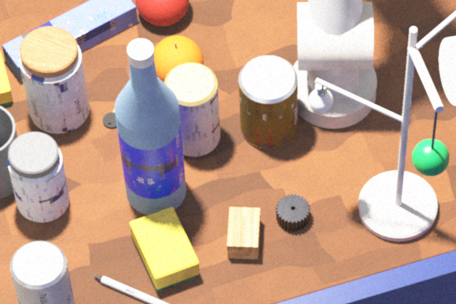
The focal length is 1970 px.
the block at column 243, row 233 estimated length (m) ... 0.06
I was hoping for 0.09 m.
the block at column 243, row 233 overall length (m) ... 0.06
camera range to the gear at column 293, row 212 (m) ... 2.46
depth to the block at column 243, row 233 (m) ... 2.44
